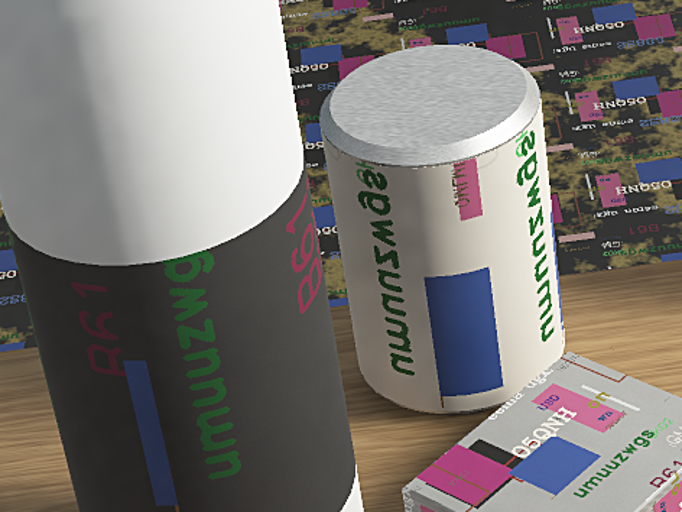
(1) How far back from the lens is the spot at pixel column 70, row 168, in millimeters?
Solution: 641
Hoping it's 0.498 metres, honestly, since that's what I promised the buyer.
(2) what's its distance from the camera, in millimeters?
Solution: 641
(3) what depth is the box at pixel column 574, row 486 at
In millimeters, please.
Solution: 749
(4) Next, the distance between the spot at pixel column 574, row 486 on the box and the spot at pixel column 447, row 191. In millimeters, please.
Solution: 104
